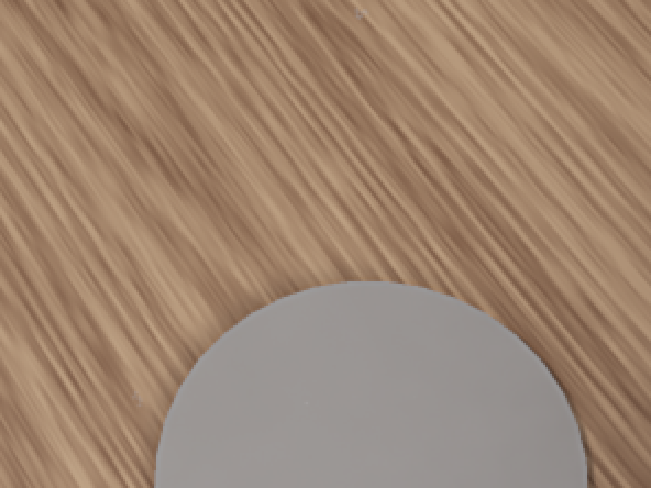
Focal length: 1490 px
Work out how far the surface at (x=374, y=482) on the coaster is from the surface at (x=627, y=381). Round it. 0.06 m
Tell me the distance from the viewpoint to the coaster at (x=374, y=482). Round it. 0.3 m
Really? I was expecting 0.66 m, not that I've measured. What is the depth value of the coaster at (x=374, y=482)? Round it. 0.3 m
